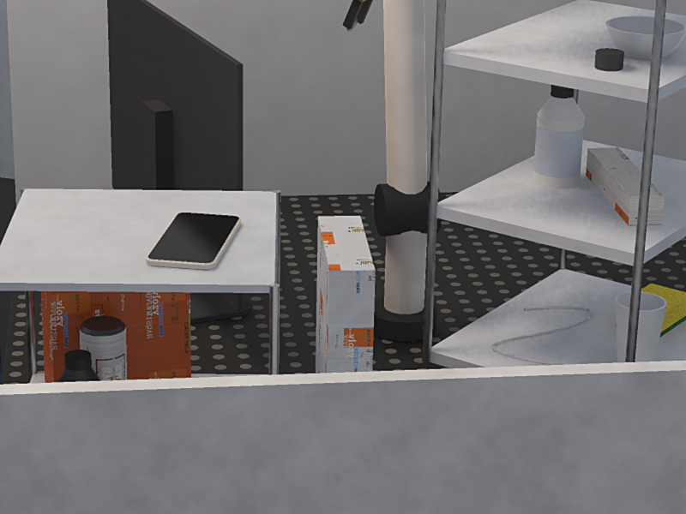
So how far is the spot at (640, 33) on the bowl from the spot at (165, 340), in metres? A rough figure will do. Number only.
0.7

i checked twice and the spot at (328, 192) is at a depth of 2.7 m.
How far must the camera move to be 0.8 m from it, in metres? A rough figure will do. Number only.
1.9

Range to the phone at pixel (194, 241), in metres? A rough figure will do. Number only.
1.8

